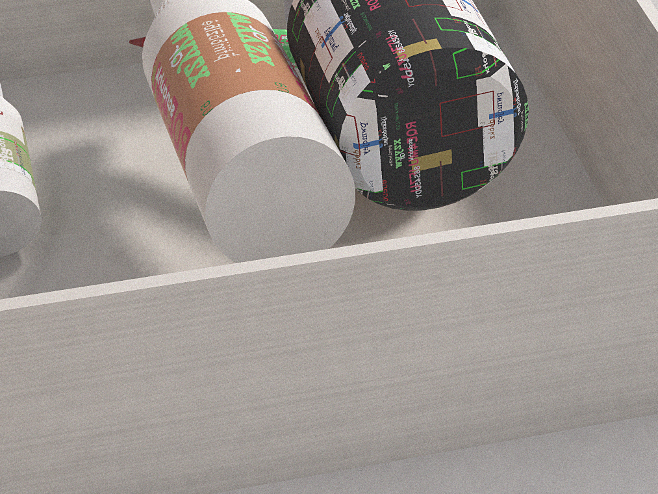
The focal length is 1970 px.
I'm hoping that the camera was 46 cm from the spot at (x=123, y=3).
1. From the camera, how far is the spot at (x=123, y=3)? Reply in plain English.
The range from the camera to the spot at (x=123, y=3) is 100 cm.
